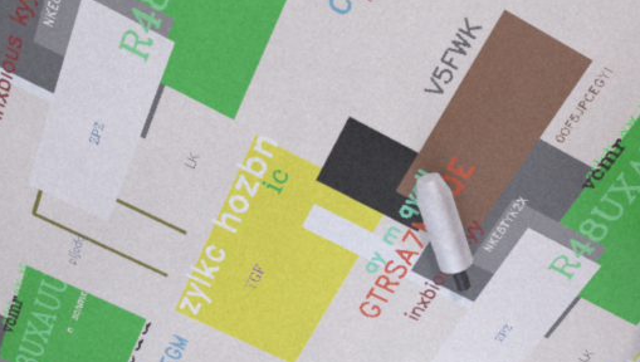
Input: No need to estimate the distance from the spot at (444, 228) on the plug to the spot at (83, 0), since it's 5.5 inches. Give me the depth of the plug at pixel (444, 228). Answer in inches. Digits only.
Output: 7.4
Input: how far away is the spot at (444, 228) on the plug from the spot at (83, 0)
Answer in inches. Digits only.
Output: 5.5
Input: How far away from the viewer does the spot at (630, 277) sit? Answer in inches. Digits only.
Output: 7.8
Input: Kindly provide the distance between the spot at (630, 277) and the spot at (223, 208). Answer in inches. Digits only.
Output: 6
